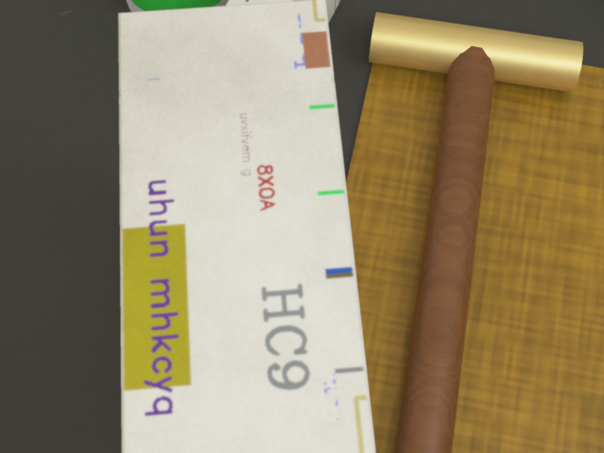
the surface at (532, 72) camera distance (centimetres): 52
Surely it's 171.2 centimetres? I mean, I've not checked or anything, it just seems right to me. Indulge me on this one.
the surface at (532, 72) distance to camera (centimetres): 52
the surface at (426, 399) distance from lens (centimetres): 44.3
